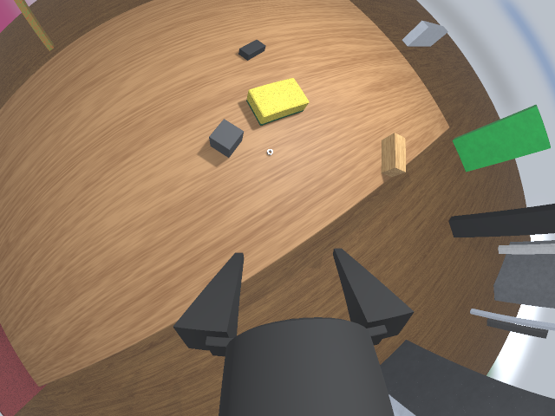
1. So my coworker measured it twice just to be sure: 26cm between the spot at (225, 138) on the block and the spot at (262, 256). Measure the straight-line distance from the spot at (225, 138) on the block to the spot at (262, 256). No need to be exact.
26cm
